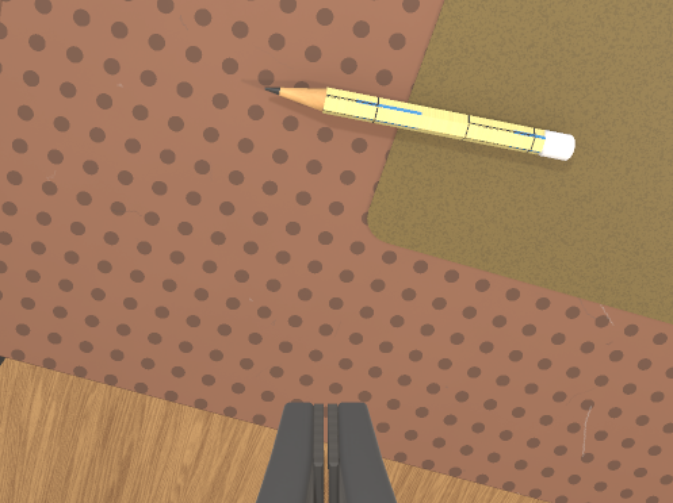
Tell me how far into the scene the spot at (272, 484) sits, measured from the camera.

About 13.3 cm

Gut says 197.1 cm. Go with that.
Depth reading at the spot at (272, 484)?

About 13.3 cm

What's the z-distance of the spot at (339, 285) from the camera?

About 35.6 cm

